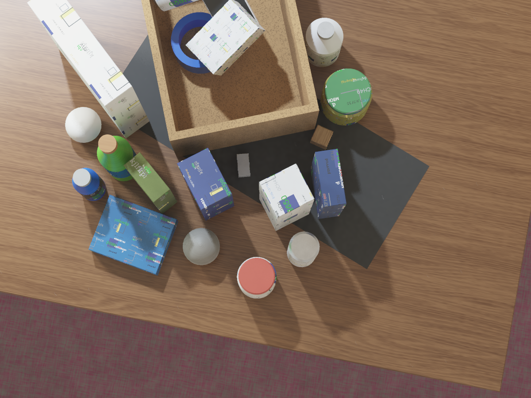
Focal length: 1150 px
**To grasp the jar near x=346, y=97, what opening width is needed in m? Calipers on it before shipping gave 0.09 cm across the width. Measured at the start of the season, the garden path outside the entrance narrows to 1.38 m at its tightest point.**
0.09 cm can't be right. It looks like about 0.09 m.

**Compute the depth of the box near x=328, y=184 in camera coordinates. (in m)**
The depth is 1.93 m.

